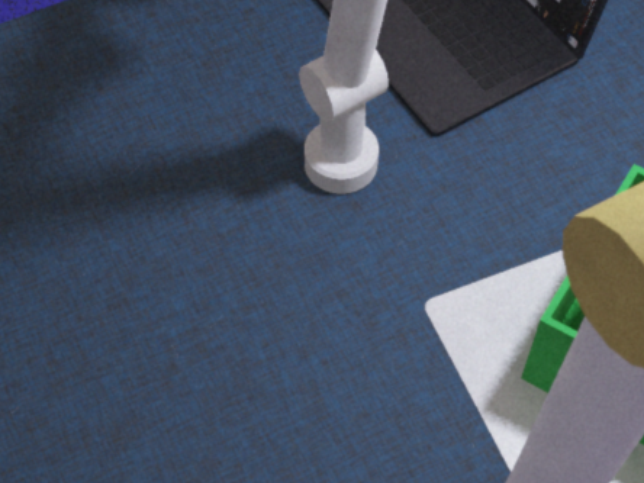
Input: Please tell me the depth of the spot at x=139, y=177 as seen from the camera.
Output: It's 130.9 cm away.
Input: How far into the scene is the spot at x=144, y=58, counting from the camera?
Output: The spot at x=144, y=58 sits about 139.8 cm away.
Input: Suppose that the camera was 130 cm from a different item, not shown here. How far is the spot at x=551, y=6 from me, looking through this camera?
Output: The depth is 138.8 cm.
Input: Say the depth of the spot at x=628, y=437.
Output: The camera is 53.8 cm from the spot at x=628, y=437.
